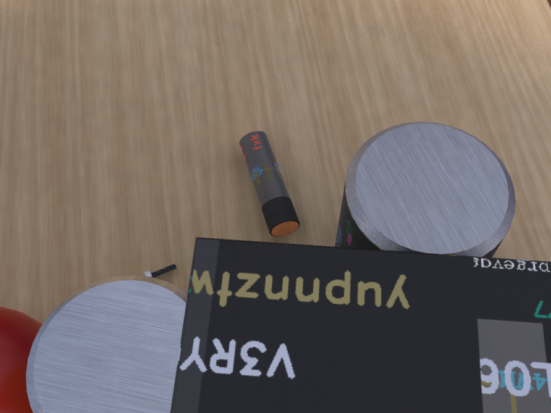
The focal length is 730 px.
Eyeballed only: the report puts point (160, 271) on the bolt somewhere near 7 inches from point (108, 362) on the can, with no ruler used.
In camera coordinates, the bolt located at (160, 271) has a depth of 16 inches.
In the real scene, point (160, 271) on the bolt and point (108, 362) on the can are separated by 5 inches, point to point.
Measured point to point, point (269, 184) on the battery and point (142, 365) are 7 inches apart.
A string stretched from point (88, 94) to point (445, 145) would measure 10 inches.
